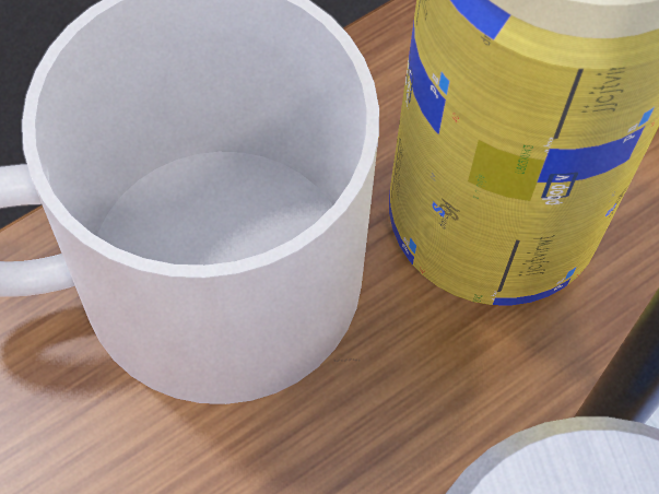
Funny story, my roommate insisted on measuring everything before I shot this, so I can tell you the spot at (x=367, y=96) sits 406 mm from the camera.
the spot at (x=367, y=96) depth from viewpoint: 406 mm
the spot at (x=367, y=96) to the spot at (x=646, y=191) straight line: 179 mm
